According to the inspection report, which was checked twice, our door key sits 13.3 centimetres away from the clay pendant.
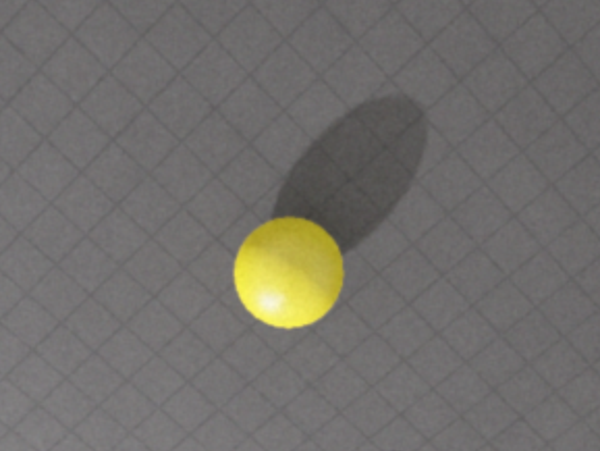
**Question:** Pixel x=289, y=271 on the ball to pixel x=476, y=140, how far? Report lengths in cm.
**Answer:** 9.6 cm.

